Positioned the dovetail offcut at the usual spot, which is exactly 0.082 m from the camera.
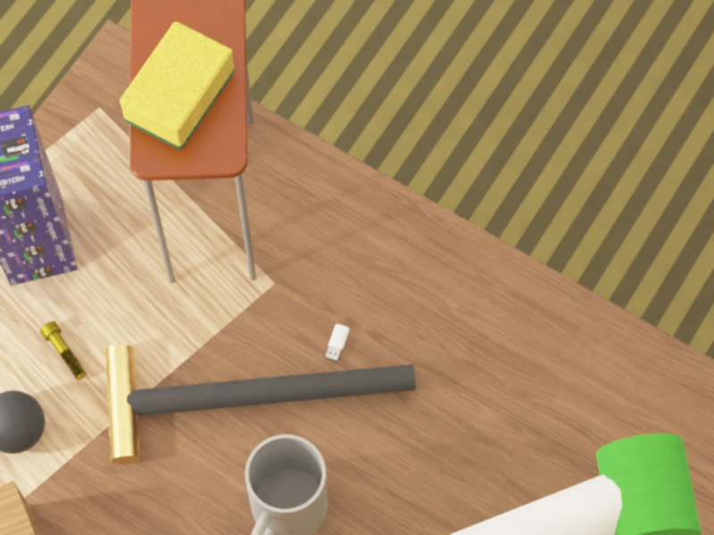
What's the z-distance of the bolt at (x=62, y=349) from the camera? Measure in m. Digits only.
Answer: 1.72
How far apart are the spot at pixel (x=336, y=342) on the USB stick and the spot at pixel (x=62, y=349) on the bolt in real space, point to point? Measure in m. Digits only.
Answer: 0.26
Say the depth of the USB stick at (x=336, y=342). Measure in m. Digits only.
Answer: 1.73
